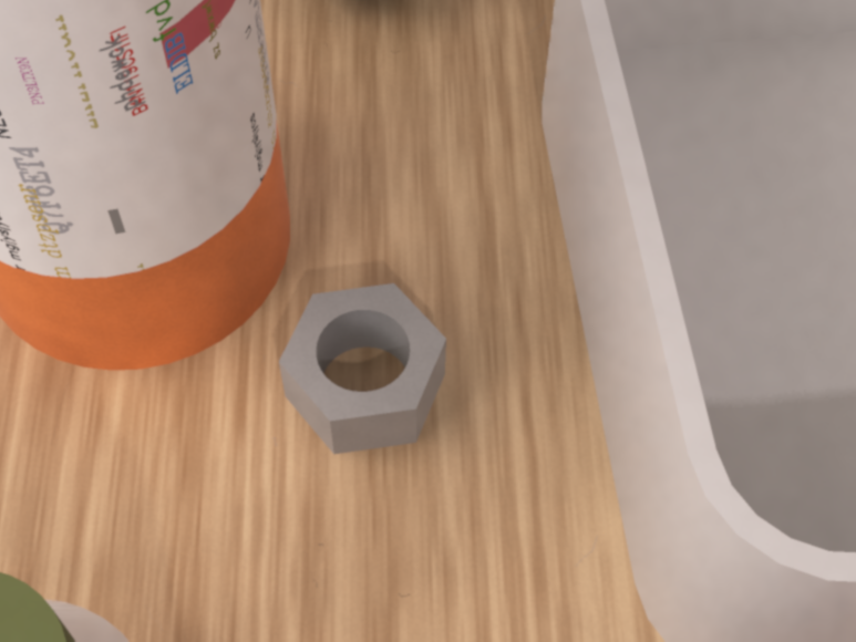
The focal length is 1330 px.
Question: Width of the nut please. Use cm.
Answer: 3.6

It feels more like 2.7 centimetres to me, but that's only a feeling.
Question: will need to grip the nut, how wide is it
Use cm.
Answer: 3.6

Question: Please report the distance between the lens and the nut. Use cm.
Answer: 30.2

